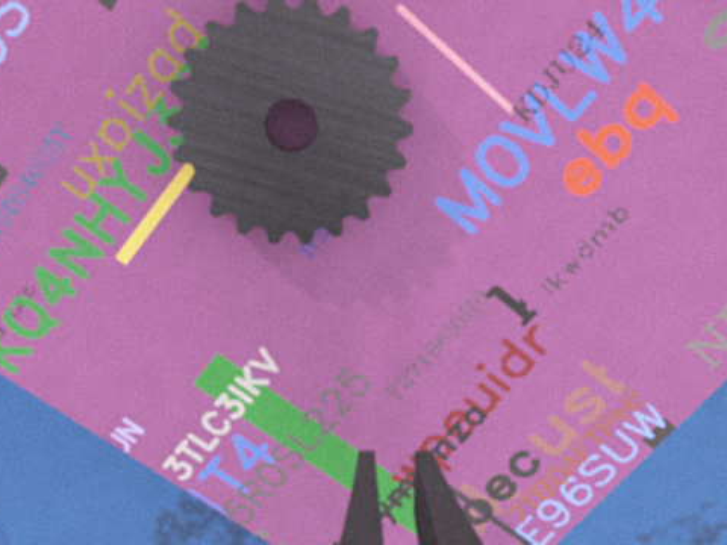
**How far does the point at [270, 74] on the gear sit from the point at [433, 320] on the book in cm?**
5.9

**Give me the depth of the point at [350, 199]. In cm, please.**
11.2

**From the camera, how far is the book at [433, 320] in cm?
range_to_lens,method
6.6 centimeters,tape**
6.6

